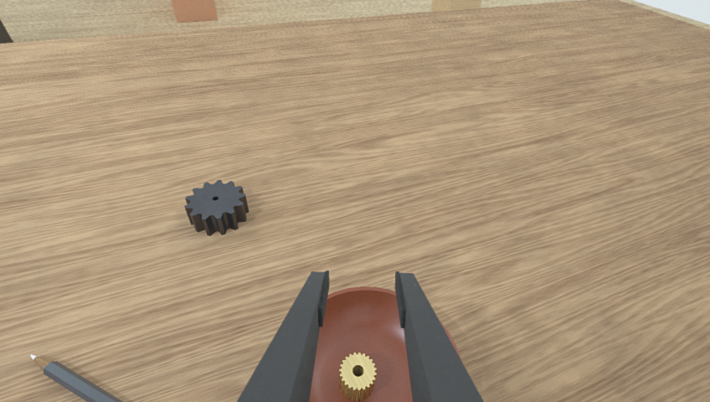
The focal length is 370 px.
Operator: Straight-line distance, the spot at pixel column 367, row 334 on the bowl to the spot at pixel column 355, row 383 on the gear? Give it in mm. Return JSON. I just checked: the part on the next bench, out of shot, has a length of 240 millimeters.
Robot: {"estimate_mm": 46}
